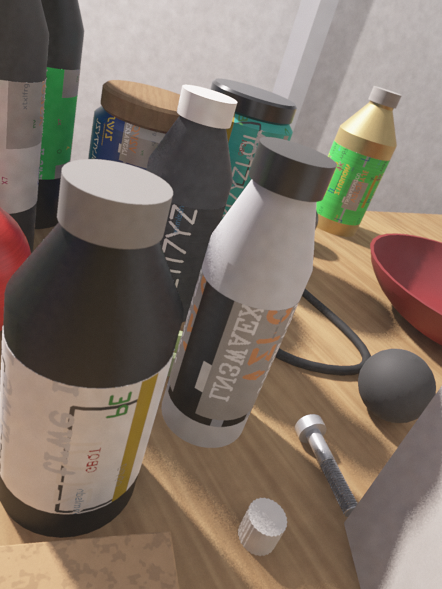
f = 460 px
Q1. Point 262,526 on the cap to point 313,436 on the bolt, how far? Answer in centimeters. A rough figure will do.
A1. 6 cm

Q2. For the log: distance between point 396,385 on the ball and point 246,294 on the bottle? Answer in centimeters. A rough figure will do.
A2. 12 cm

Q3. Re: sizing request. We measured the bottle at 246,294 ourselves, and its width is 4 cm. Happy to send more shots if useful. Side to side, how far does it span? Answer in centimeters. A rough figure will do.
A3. 4 cm

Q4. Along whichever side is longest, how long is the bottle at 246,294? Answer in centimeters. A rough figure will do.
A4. 14 cm

